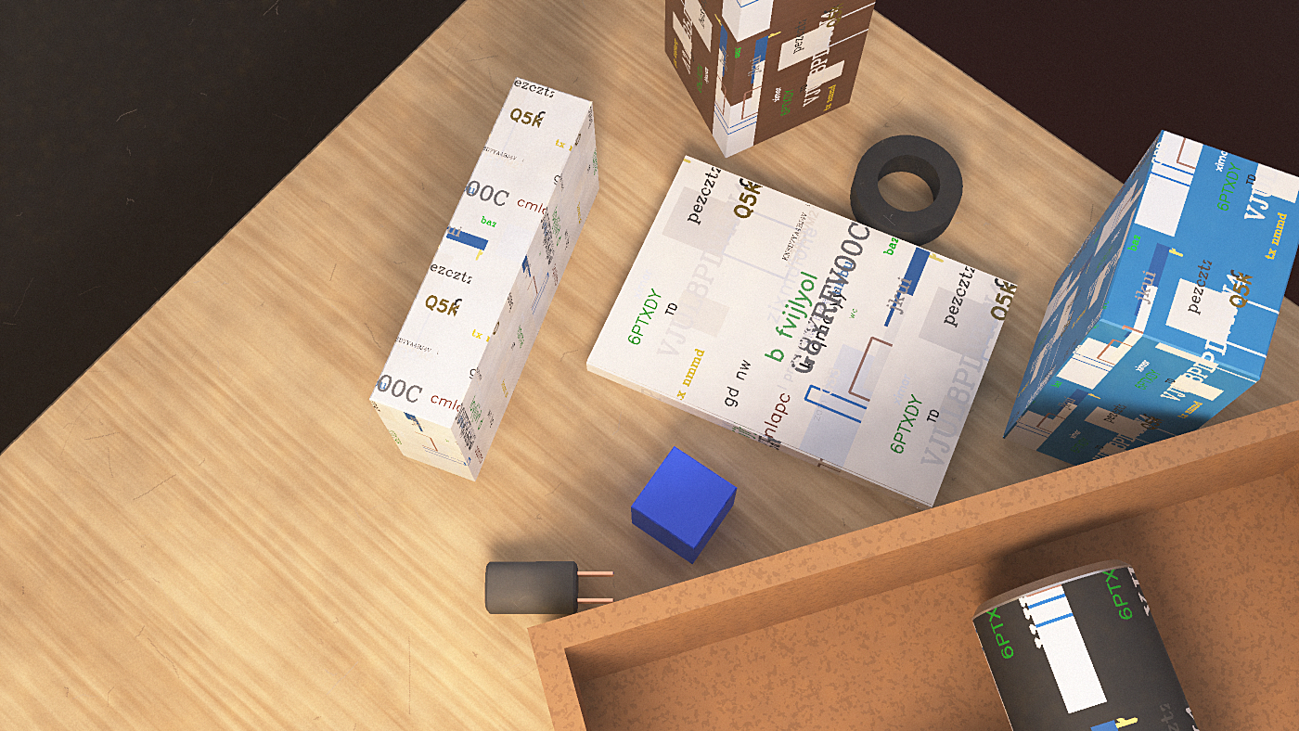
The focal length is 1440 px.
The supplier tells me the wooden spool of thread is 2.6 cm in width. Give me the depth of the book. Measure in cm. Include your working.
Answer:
True size ≈ 12.6 cm
Edge pixels: (756, 441), (844, 218)
Apparent size = √((844 − 756)² + (441 − 218)²) = 240 px
Depth = focal length × true size ÷ apparent size = 1440 × 12.6 ÷ 240 = 75.6 cm
